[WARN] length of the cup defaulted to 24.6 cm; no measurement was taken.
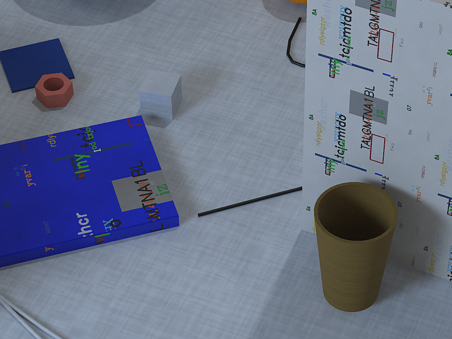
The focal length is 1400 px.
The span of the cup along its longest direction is 11.5 cm.
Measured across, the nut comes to 3.6 cm.
